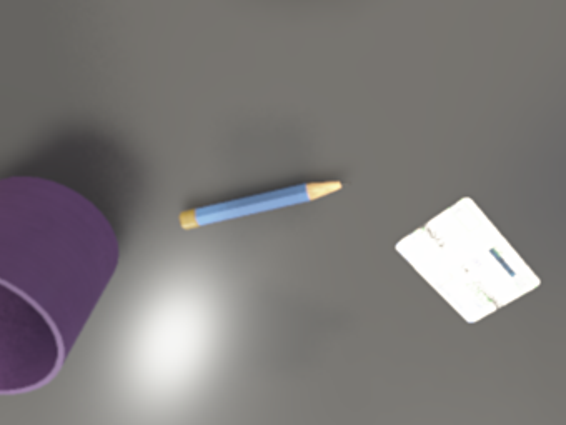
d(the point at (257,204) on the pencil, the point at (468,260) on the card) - 14 cm
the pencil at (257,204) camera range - 31 cm
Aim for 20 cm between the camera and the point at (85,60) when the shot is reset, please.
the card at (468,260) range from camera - 33 cm
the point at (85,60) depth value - 29 cm
